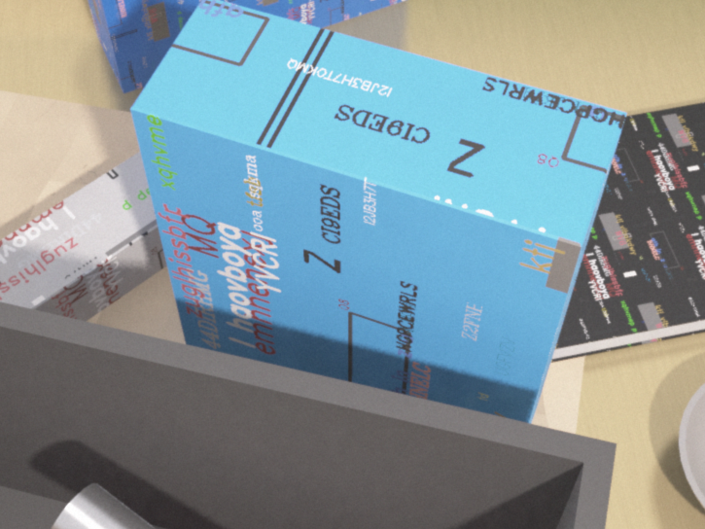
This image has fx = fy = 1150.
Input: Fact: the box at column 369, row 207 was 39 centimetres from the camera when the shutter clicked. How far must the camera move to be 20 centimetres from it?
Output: That comes to 19 centimetres.
